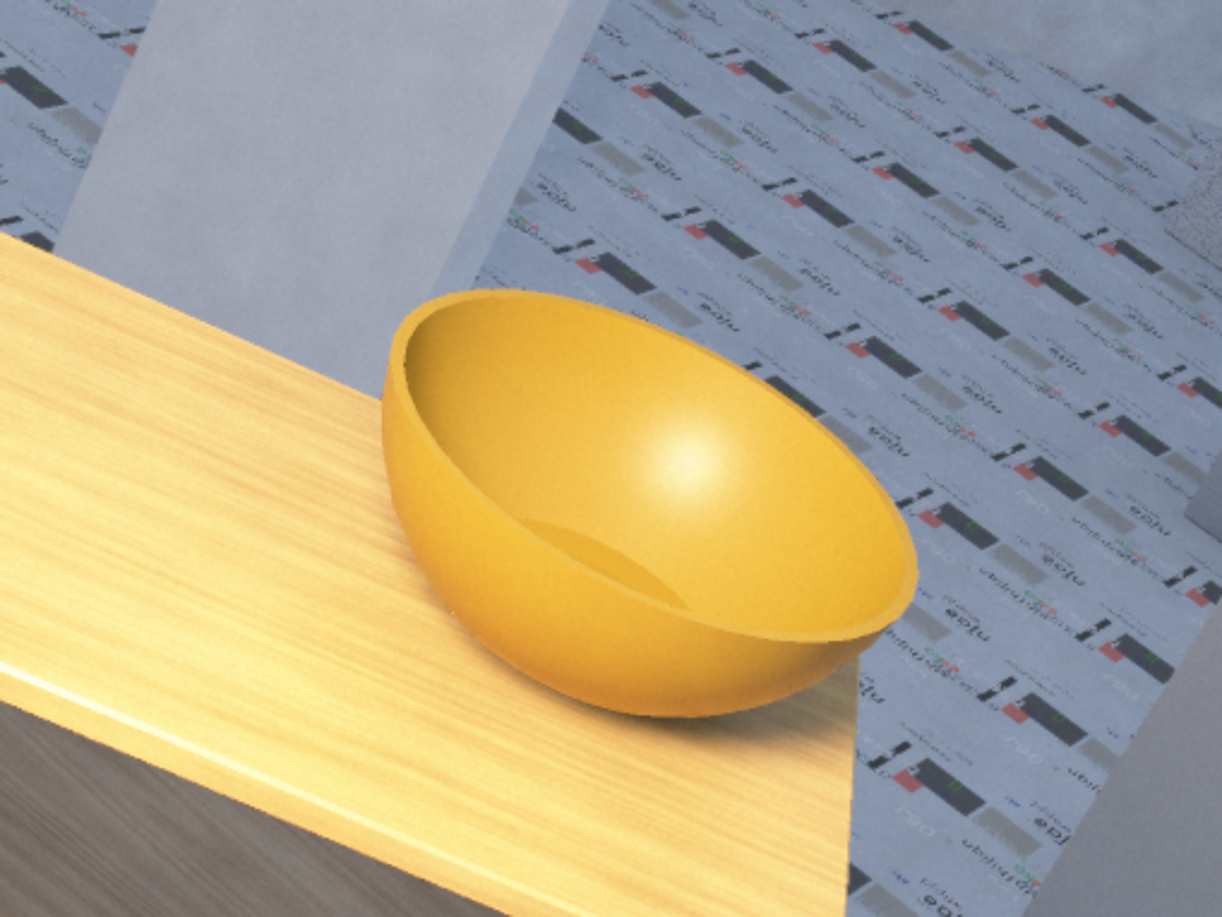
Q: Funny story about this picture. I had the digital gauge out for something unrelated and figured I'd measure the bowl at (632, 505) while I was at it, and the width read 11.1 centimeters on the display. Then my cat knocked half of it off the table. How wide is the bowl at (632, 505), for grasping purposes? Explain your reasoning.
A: Physical size ≈ 11.1 cm (your figure)
No estimate is needed, so the answer is 11.1 cm.
